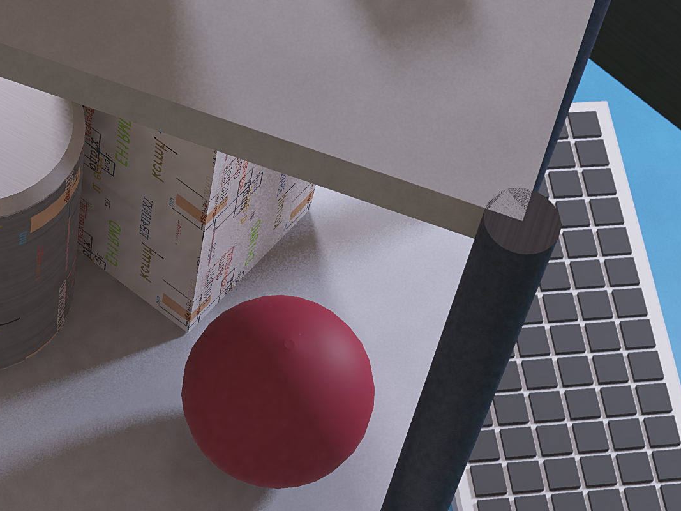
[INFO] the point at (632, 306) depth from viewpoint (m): 1.208
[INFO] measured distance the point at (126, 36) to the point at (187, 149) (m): 0.197
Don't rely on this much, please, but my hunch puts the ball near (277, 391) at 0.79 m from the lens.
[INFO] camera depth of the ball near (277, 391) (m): 0.761
